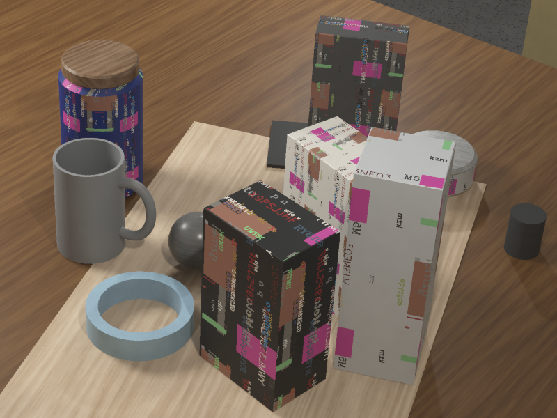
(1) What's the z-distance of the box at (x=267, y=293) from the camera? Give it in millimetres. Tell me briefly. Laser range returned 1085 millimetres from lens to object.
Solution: From what you told me, 1085 mm.
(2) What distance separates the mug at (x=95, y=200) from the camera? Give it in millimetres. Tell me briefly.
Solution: It's 1259 mm away.
